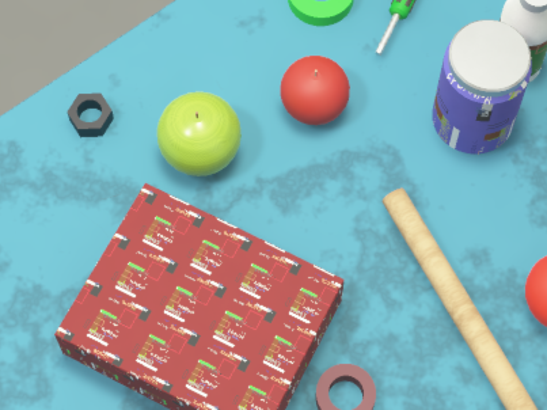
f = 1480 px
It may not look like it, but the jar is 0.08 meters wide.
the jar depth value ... 1.34 meters
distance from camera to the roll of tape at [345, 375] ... 1.35 meters
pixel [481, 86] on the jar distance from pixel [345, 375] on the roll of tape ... 0.29 meters
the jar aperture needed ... 0.08 meters
